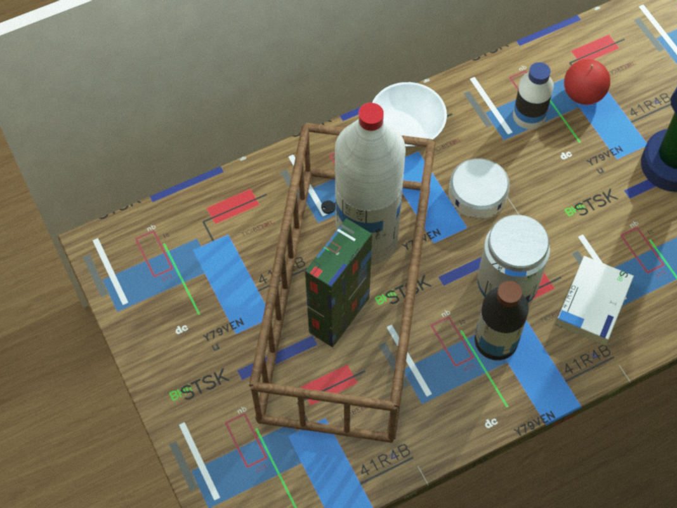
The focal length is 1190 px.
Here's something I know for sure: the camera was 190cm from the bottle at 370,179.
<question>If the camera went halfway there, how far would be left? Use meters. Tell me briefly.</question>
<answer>That would be 0.95 metres.</answer>
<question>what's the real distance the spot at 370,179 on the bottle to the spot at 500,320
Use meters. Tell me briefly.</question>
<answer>I get 0.32 metres.</answer>
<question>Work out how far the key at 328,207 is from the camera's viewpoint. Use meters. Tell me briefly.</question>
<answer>Depth: 2.22 metres.</answer>
